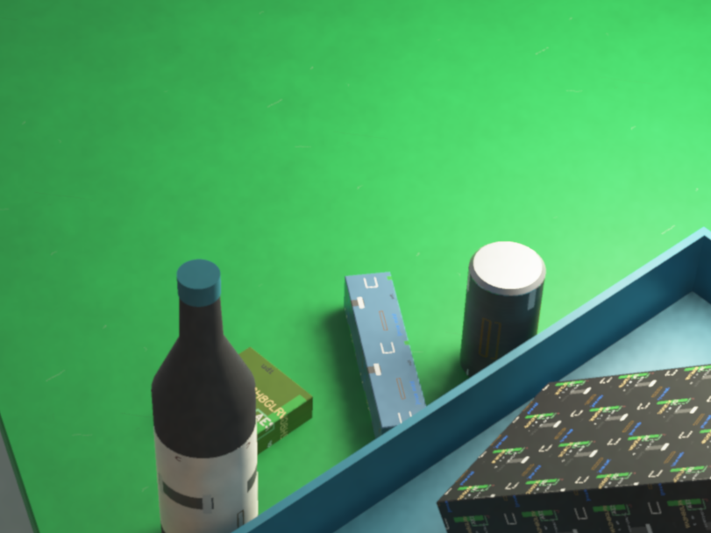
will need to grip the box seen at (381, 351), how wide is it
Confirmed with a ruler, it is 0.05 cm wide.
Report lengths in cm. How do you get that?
0.05 cm can't be right, so I'll go by the picture.
Distance from the camera: about 162.6 cm
Endpoints: (357, 358), (409, 346)
Span in the image = sqrt((409 - 357)^2 + (358 - 346)^2) = 53 px
Focal length: about 1870 px
Real span = distance from the camera * span in the image / focal length = 162.6 * 53 / 1870 = 4.6 cm
